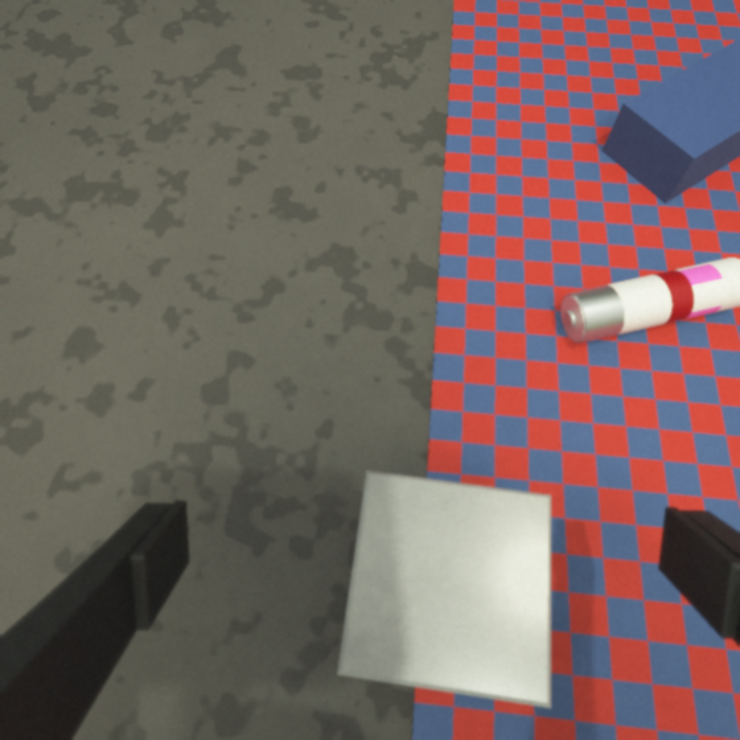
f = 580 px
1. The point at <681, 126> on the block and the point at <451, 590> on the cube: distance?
15.8 centimeters
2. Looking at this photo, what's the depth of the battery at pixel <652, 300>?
15.6 centimeters
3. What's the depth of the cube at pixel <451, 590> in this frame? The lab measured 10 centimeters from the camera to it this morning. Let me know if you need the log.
10 centimeters
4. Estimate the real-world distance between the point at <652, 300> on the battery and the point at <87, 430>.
15.2 centimeters
